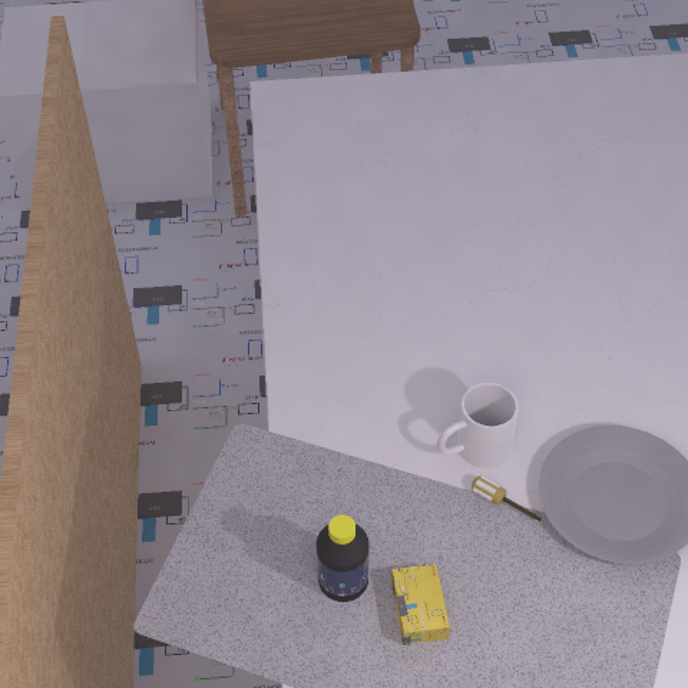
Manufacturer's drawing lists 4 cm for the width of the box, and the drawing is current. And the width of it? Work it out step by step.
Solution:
True span ≈ 4.0 cm (given)
Answer: 4.0 cm
